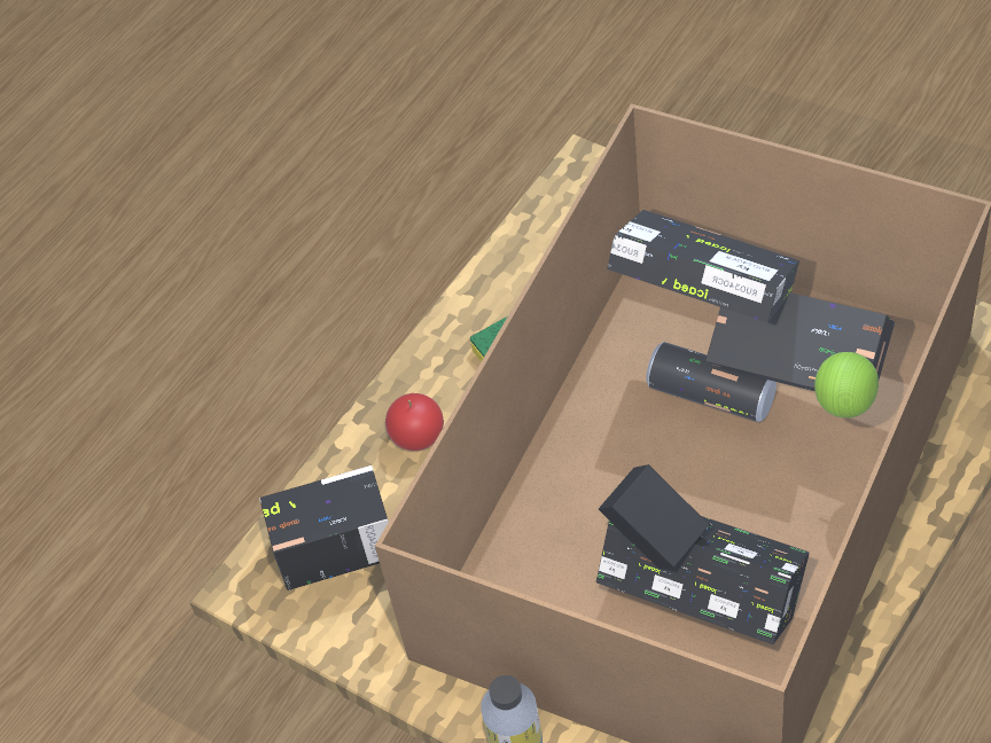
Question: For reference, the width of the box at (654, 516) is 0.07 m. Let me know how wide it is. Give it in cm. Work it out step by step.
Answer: Real span ≈ 7.0 cm (given)
So the width is 7.0 cm.
